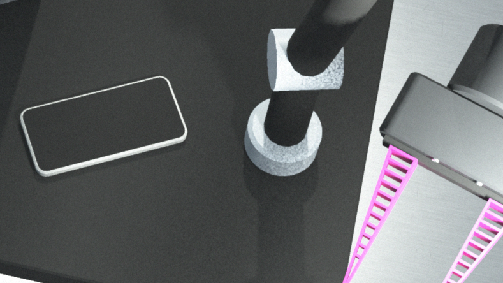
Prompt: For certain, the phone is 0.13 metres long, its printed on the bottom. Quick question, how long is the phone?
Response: 0.13 metres

